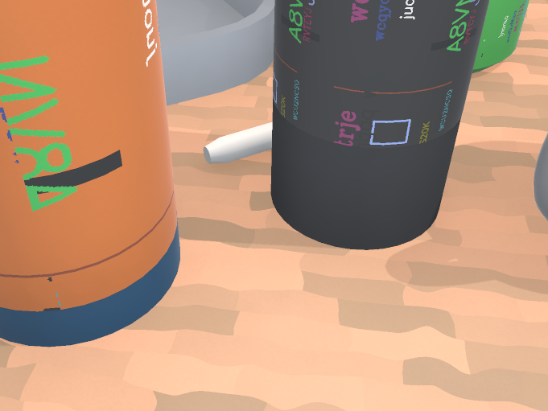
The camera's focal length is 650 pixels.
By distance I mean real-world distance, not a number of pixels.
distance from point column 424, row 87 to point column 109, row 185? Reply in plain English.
A straight line from point column 424, row 87 to point column 109, row 185 would be 8.7 cm long.
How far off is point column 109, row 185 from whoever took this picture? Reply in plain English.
Point column 109, row 185 sits 15.4 cm from the camera.
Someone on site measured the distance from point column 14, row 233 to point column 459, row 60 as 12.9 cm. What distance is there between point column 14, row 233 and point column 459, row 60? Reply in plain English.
The 3D distance between point column 14, row 233 and point column 459, row 60 comes to 12.9 cm.
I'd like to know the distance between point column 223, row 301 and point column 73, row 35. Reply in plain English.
Measured in 3D, the distance from point column 223, row 301 to point column 73, row 35 is 9.8 cm.
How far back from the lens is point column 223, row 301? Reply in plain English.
Relative to the camera, point column 223, row 301 sits at a depth of 20.2 cm.
